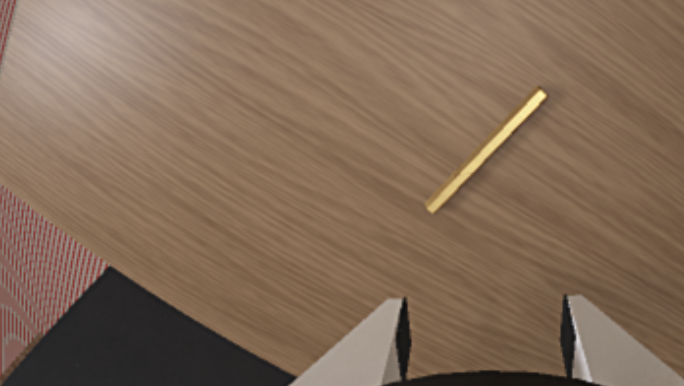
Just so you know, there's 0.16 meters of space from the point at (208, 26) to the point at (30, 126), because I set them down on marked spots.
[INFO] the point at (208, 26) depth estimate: 0.29 meters
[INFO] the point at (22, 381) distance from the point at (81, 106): 0.48 meters
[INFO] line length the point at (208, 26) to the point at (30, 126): 0.16 meters
